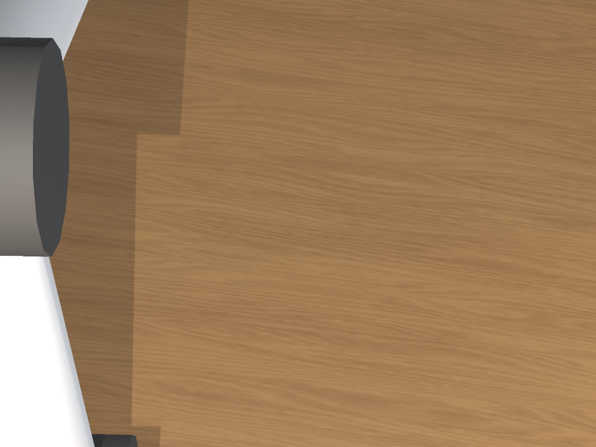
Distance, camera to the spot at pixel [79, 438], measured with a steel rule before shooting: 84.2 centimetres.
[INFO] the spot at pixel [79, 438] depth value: 84.2 centimetres
